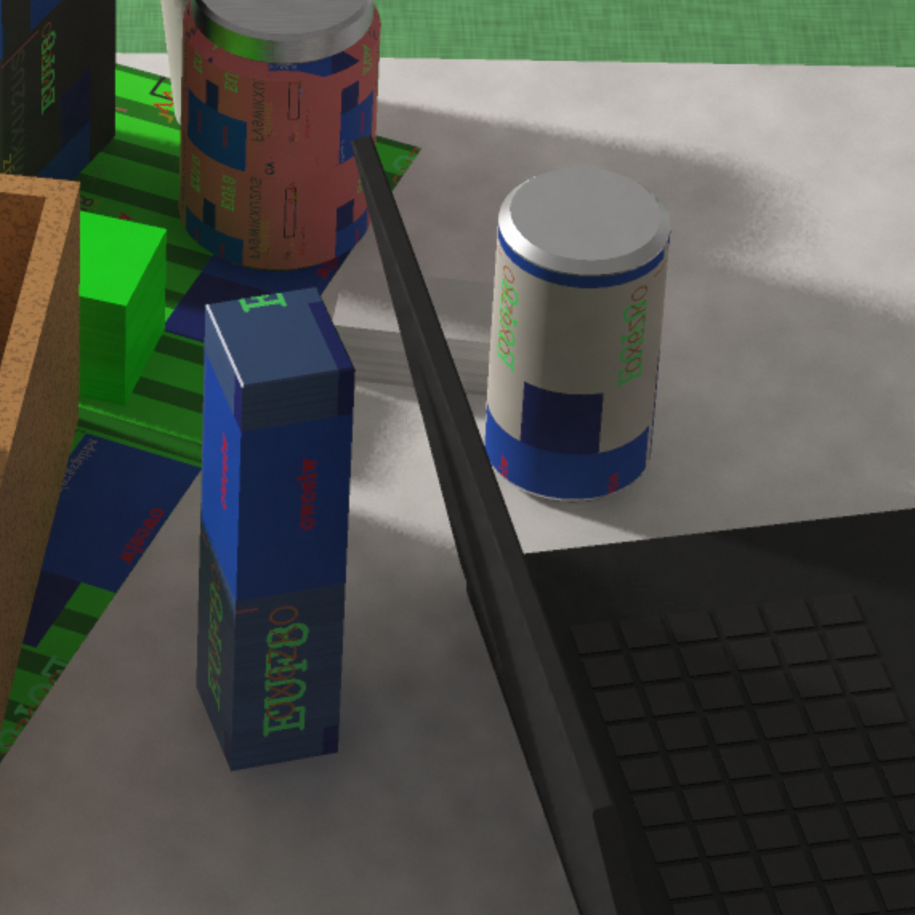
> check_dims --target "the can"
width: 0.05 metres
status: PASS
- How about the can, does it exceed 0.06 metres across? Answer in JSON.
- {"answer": false}
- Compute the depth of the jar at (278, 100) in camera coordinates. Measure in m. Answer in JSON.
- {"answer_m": 1.83}
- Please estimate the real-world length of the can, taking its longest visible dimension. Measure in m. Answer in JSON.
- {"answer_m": 0.1}
